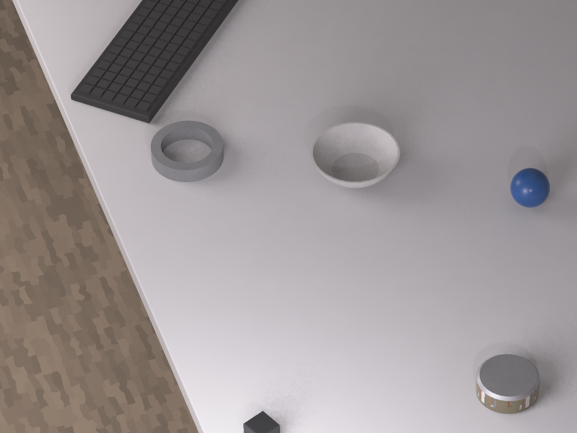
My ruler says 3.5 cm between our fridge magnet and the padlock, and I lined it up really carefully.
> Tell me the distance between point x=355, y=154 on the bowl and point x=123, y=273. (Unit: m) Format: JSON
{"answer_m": 1.05}
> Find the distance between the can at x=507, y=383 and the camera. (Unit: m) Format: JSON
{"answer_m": 4.07}
